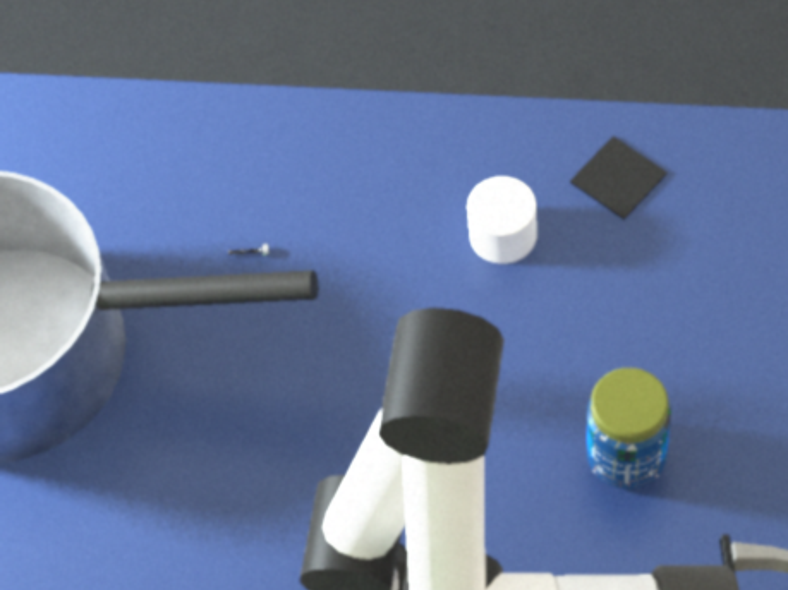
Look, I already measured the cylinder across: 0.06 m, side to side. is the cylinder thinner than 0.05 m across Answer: No
